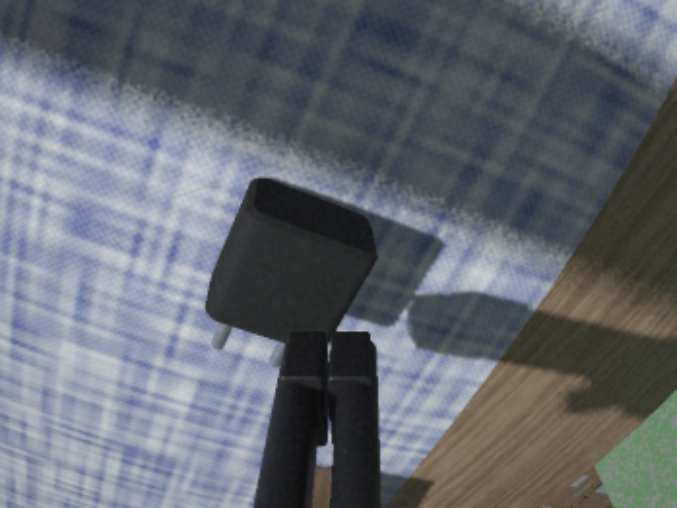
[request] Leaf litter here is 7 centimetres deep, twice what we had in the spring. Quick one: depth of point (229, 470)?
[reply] roughly 22.9 centimetres
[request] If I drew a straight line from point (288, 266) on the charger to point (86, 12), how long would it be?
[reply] roughly 8.5 centimetres
